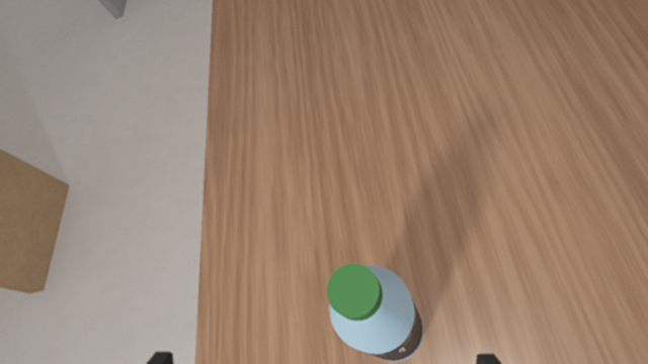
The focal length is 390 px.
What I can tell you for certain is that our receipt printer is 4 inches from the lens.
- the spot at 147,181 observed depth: 63 inches.
